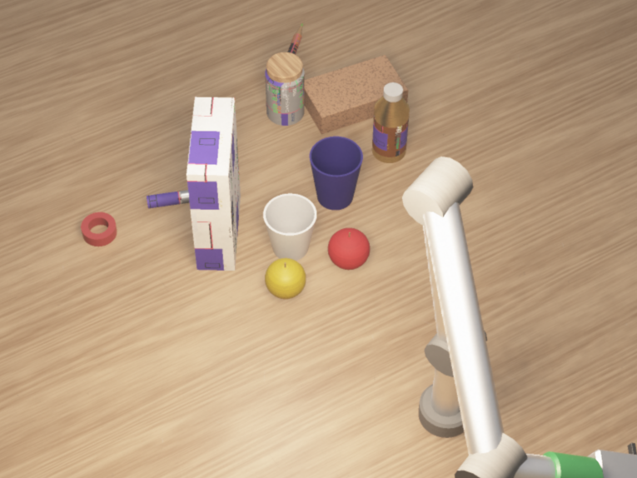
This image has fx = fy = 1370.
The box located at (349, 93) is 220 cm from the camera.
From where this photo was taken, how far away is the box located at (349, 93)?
220 cm

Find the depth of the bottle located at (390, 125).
209 cm

